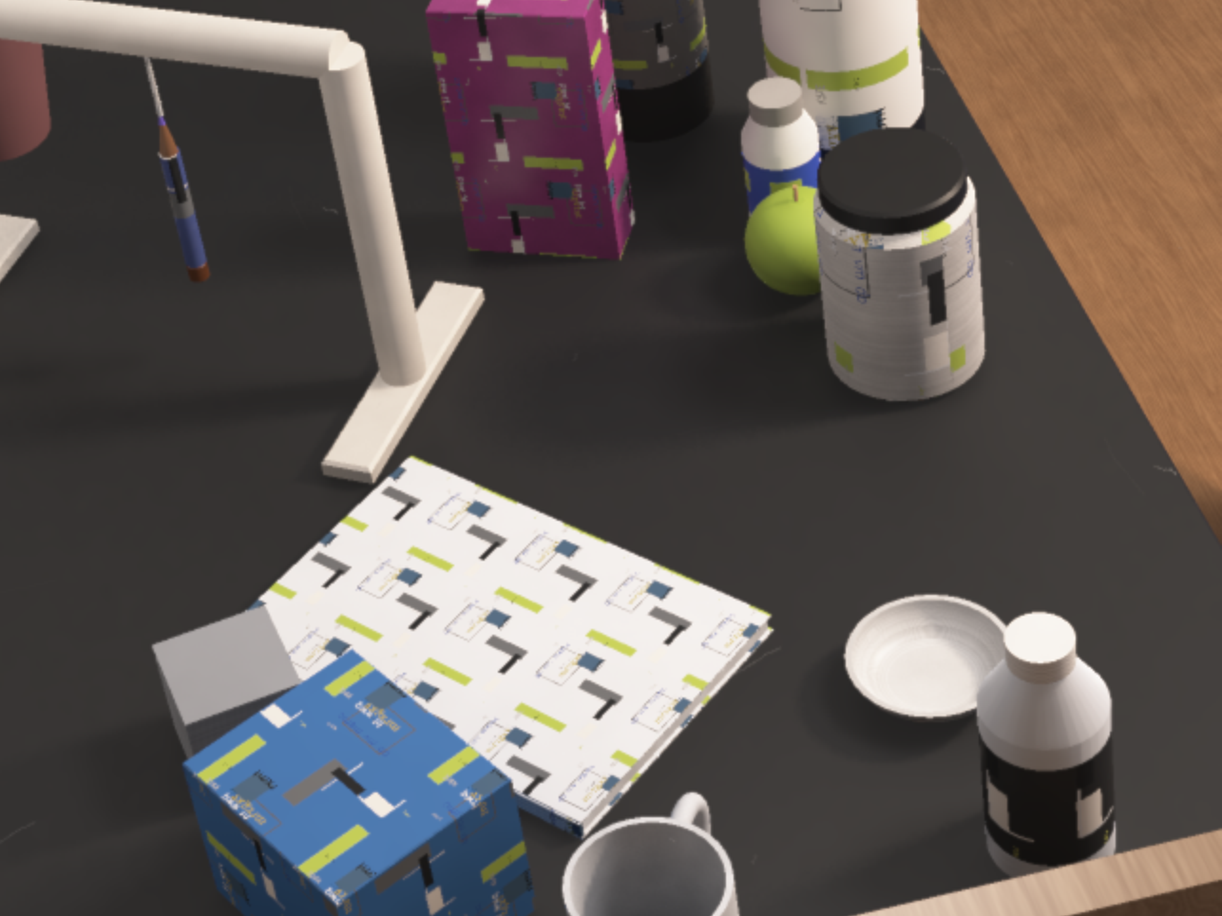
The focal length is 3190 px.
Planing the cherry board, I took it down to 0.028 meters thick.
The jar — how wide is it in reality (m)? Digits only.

0.08

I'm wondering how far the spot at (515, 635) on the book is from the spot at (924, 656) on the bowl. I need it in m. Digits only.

0.2

